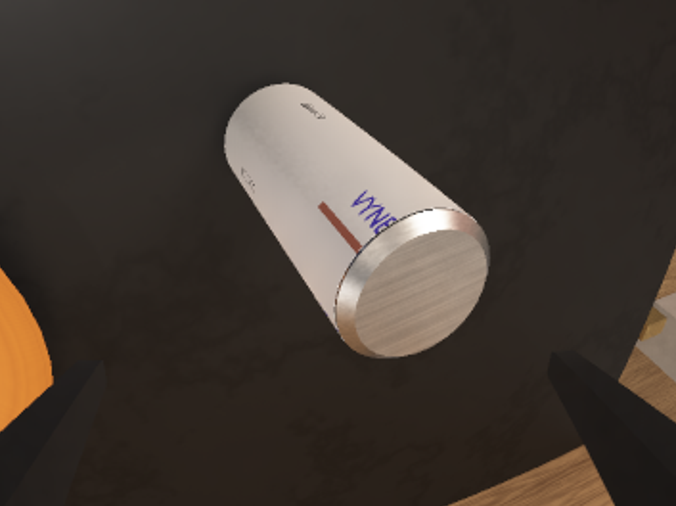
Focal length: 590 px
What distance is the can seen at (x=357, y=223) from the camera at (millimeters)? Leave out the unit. 163
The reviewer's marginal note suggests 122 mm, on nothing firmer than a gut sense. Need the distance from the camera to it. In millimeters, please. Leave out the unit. 163
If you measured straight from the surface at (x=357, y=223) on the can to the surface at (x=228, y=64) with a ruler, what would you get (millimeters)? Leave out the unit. 122
